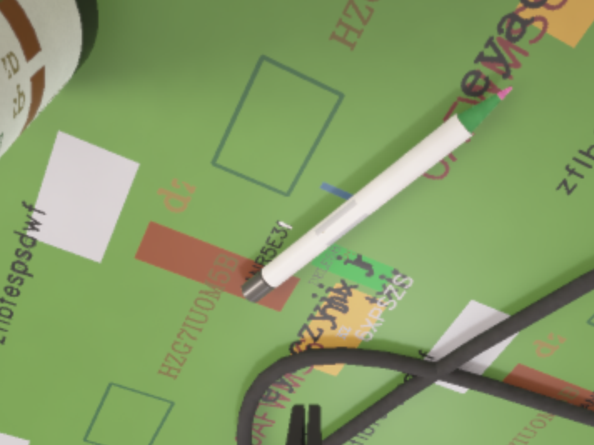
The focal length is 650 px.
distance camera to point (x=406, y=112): 19.7 cm
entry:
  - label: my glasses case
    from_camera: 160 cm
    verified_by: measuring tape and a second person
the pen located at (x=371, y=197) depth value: 20.6 cm
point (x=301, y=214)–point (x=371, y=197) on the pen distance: 2.7 cm
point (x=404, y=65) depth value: 18.9 cm
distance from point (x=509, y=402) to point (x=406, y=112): 14.2 cm
